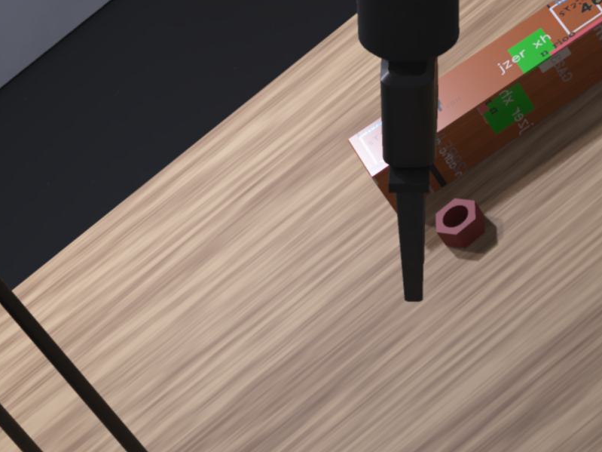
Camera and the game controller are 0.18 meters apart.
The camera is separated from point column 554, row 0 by 1.99 meters.
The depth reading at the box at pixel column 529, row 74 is 1.97 meters.
